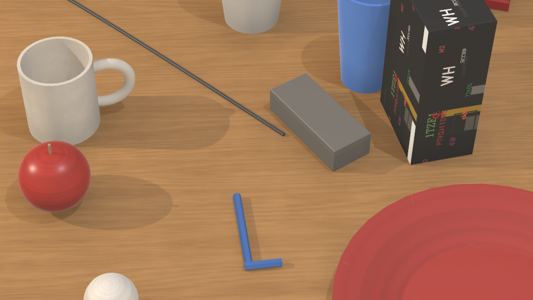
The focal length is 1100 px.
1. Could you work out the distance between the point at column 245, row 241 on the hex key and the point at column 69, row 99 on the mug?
0.204 meters
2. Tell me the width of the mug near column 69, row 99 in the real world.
0.103 meters
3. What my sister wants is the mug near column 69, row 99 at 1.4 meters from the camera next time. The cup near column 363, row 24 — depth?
0.997 meters
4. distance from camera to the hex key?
0.921 meters
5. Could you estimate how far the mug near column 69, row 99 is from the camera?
0.978 meters
